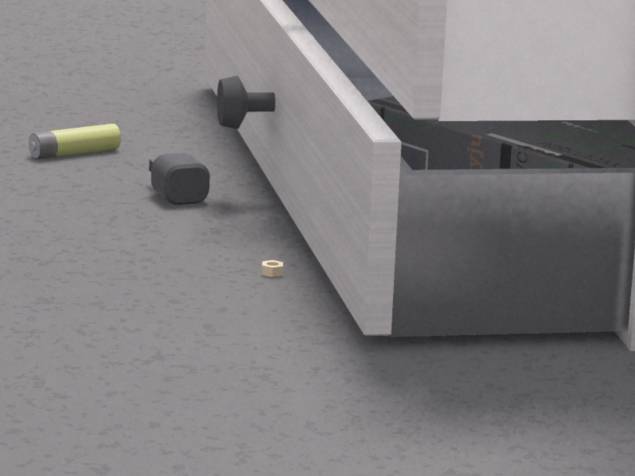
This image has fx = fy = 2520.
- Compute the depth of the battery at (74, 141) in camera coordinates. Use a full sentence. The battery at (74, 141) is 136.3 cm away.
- Along the camera's viewing axis, the battery at (74, 141) is 136.3 cm out.
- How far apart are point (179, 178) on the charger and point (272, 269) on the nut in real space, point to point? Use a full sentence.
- As the crow flies, point (179, 178) on the charger to point (272, 269) on the nut is 12.3 cm.
